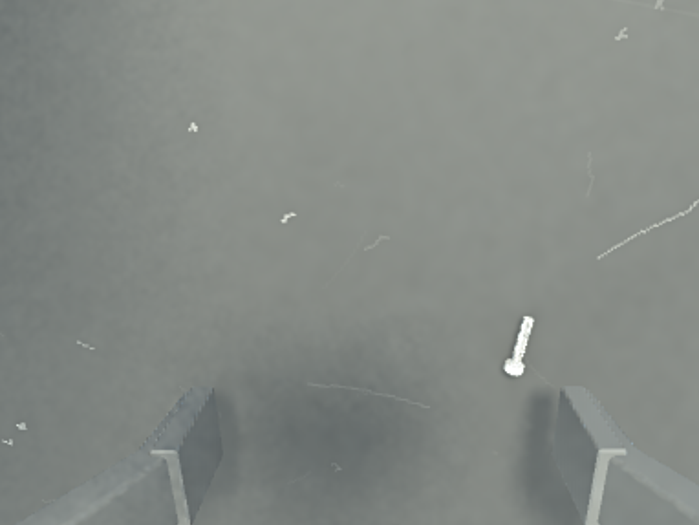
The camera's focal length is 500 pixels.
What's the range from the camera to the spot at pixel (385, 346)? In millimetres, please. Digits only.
155
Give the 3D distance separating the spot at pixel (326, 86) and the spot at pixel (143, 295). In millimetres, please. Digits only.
82
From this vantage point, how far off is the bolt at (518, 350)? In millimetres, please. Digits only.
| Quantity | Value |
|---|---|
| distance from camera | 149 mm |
149
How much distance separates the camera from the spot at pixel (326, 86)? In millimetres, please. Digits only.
132
